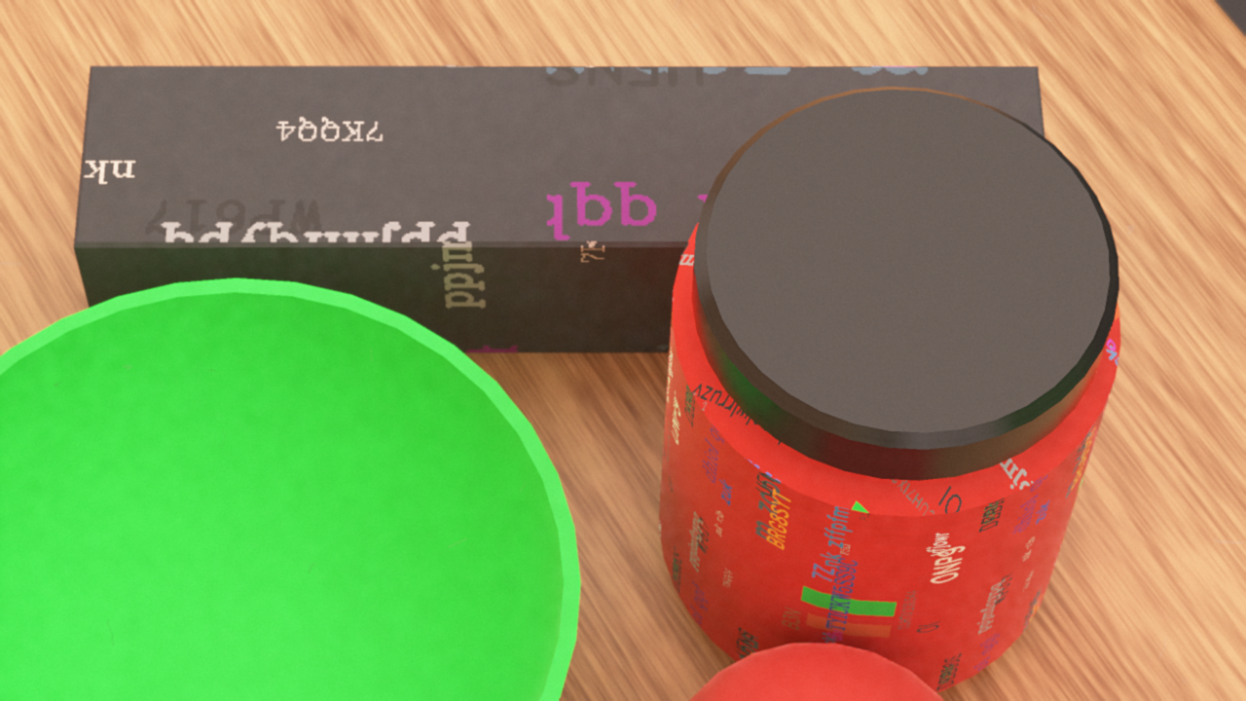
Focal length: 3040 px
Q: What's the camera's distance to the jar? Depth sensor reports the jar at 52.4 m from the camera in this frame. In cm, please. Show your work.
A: 52.4 m can't be right, so I'll go by the picture.
Real size ≈ 7.5 cm
Edges: (670, 350), (1102, 416)
Apparent size = √((1102 − 670)² + (416 − 350)²) = 437 px
Depth = focal length × real size / apparent size = 3040 × 7.5 / 437 = 52.2 cm
